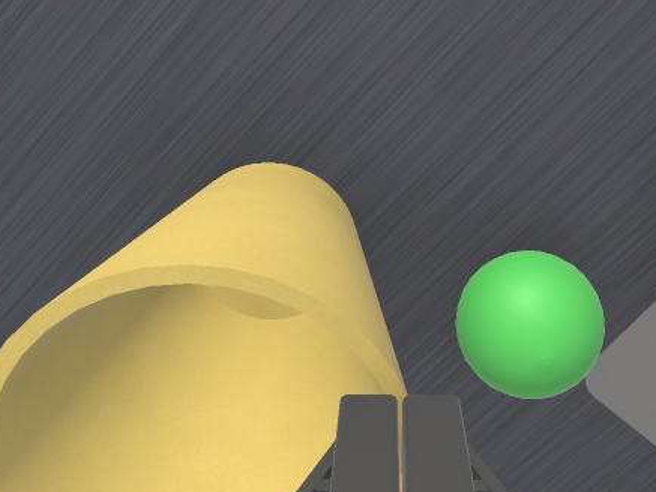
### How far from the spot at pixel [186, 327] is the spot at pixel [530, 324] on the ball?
Around 8.8 cm

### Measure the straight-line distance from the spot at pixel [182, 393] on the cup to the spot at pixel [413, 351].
Around 7.5 cm

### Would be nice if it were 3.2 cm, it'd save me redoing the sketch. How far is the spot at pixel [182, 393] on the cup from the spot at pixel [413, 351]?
Around 7.5 cm

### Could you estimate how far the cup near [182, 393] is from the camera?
Around 17.7 cm

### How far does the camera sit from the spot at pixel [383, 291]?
Around 21.4 cm

